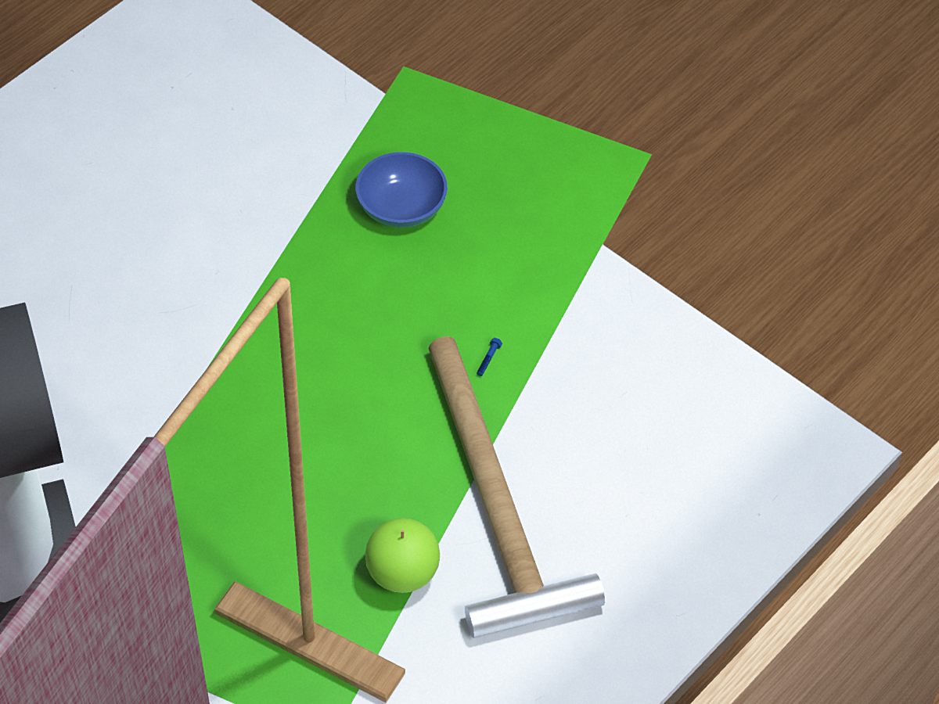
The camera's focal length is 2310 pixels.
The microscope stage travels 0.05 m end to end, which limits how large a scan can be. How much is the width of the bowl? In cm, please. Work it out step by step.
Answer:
Depth ≈ 210.5 cm
Edges: (356, 189), (447, 189)
Apparent span = 447 - 356 = 91 px
Actual span = depth * apparent span / focal length = 210.5 * 91 / 2310 = 8.3 cm
